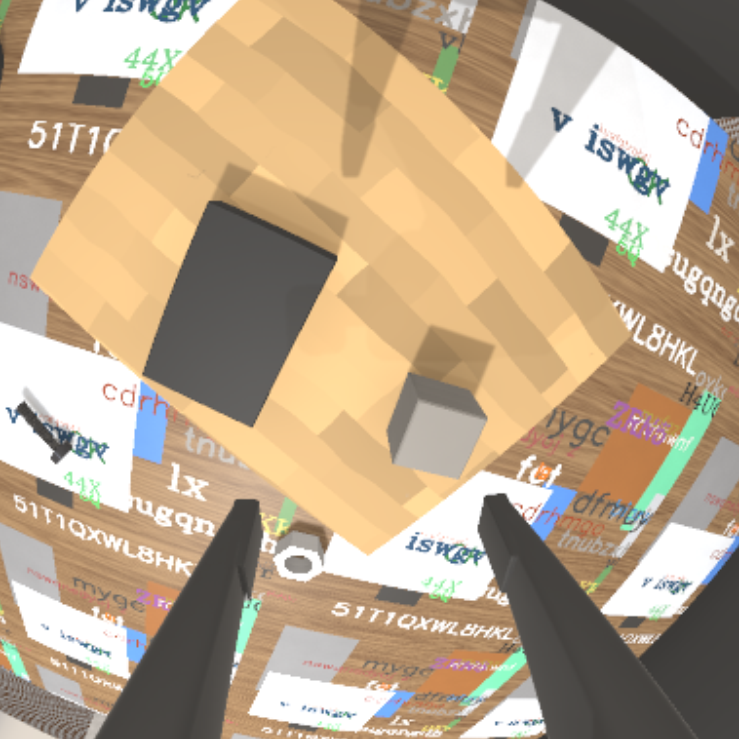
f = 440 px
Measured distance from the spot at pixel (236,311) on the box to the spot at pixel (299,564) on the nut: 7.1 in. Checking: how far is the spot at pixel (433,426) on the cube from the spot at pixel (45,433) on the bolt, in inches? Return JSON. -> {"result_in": 9.5}
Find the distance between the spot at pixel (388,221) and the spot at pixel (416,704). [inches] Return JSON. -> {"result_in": 18.1}
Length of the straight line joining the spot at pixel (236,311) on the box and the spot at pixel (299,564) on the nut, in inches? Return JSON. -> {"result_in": 7.1}
